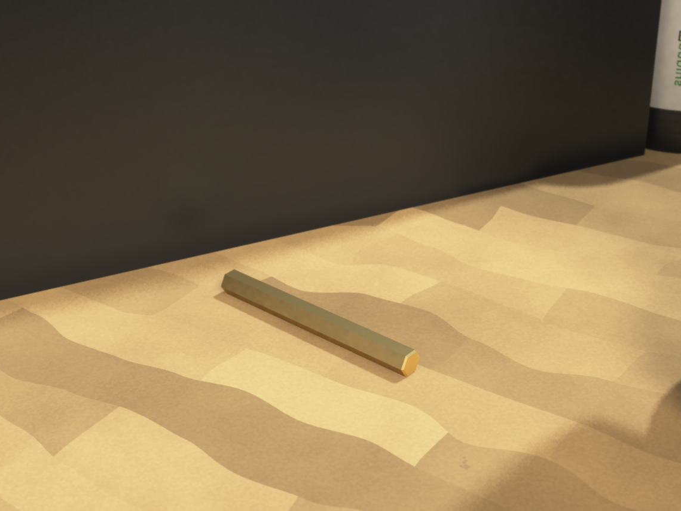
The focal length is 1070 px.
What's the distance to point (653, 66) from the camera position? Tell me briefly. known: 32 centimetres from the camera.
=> Relative to the camera, point (653, 66) sits at a depth of 32 centimetres.
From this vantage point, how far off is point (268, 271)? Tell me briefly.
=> Point (268, 271) is at a depth of 27.8 centimetres.
